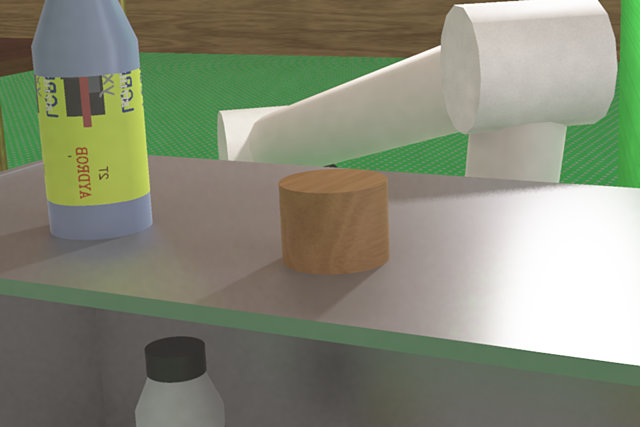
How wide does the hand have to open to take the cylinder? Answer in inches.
1.6 inches
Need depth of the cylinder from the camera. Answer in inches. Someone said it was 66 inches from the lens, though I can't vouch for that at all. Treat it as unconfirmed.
17.2 inches
